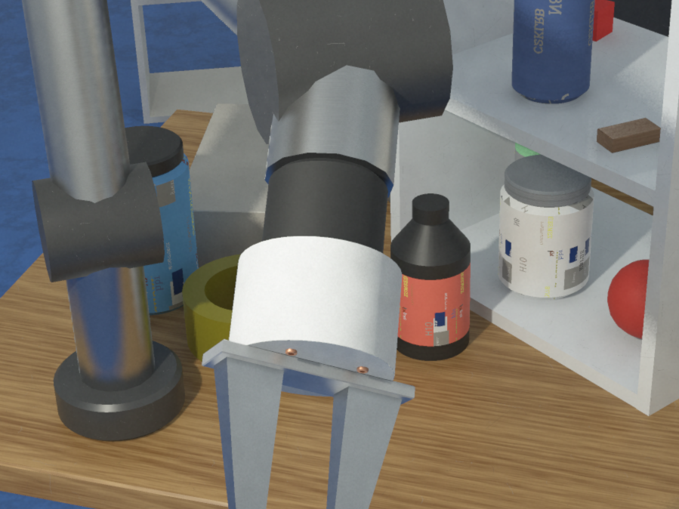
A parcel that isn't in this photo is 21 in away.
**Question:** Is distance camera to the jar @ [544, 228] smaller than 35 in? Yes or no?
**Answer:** no

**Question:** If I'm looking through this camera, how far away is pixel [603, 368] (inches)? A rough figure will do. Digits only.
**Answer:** 47

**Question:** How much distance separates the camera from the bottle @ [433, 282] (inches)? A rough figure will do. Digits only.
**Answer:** 47

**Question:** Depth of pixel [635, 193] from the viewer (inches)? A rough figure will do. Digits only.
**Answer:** 43

